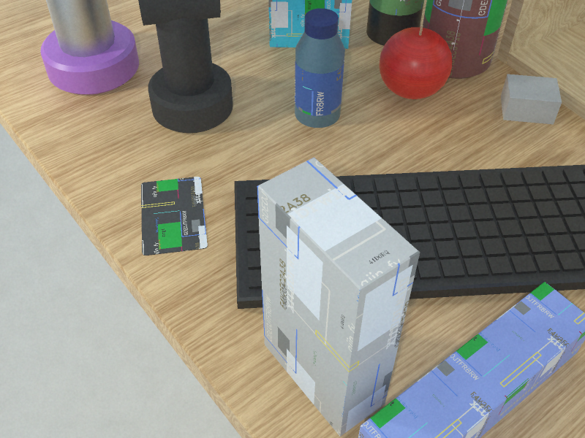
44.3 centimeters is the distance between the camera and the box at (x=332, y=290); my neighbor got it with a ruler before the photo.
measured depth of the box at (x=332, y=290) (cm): 44.3
